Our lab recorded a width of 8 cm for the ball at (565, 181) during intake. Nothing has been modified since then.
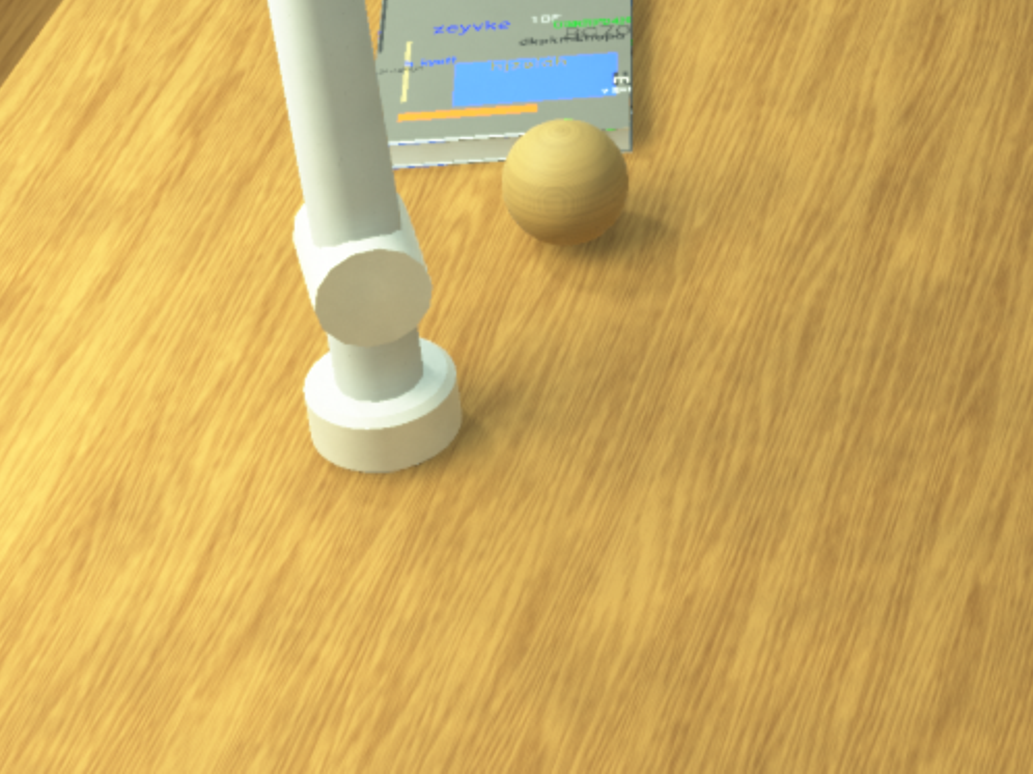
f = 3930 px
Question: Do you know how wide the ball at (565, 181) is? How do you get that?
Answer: Actual size: about 8.0 cm (your figure)
So the width is 8.0 cm.
